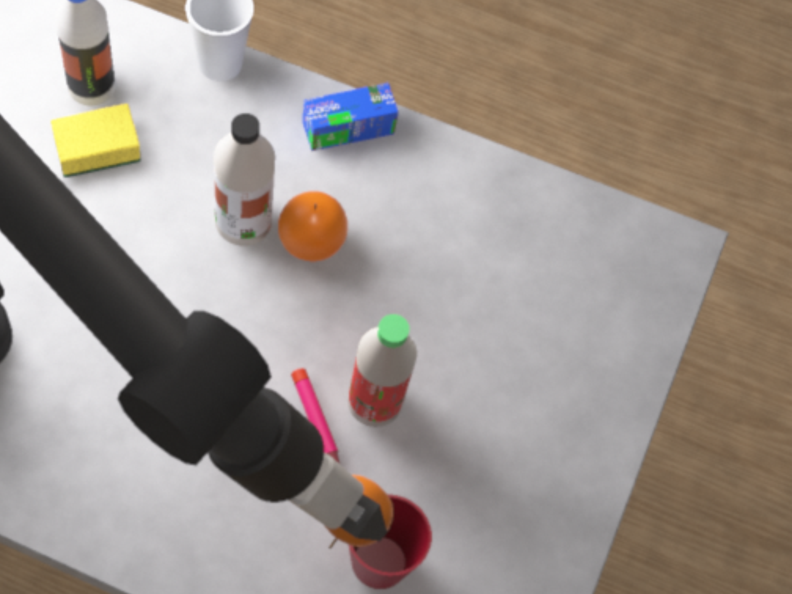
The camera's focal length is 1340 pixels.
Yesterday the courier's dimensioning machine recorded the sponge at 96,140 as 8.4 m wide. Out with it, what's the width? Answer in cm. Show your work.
8.4 m can't be right, so I'll go by the picture.
Depth: about 154.6 cm
Opposite edges: (57, 148), (135, 132)
Apparent span = sqrt((135 - 57)^2 + (148 - 132)^2) = 80 px
Physical span = depth * apparent span / focal length = 154.6 * 80 / 1340 = 9.2 cm
